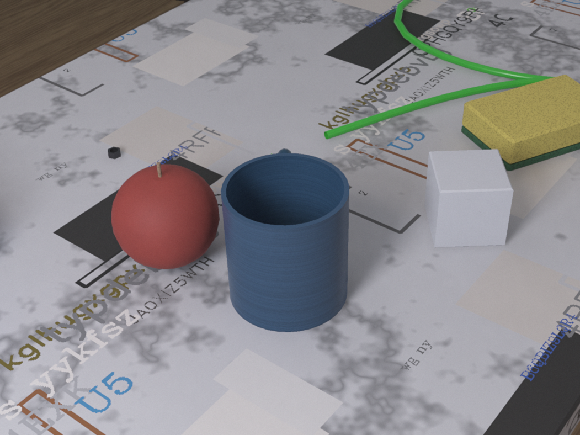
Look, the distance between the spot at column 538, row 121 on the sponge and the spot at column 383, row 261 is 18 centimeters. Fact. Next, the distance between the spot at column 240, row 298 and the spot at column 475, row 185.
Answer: About 16.8 centimeters
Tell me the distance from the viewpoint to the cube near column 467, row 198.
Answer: About 57.7 centimeters
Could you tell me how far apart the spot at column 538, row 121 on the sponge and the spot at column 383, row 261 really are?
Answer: 18 centimeters
